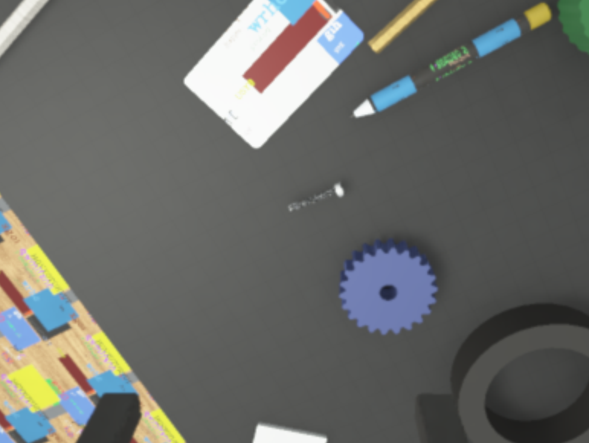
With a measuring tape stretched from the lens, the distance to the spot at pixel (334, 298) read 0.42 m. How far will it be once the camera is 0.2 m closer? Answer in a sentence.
That comes to 0.22 m.
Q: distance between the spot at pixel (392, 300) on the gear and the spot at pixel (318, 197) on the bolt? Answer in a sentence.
A straight line from the spot at pixel (392, 300) on the gear to the spot at pixel (318, 197) on the bolt would be 0.093 m long.
